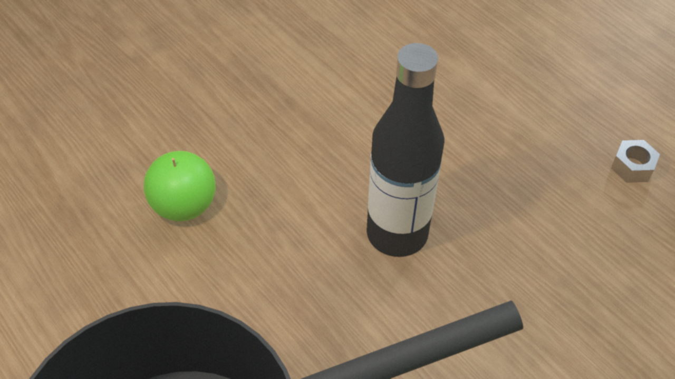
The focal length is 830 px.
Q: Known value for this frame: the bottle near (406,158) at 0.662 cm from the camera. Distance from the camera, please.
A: I think there's been a mix-up: it looks like 0.662 m, not 0.662 cm.
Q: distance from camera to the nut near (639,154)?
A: approximately 0.842 m
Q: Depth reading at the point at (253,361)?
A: approximately 0.643 m
